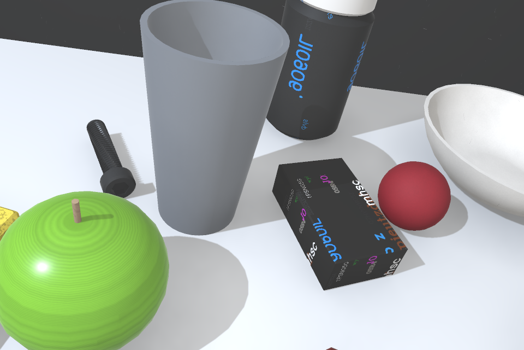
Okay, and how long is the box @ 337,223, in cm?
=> around 8 cm
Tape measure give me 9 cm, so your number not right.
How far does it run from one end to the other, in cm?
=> 9 cm, as you mentioned.
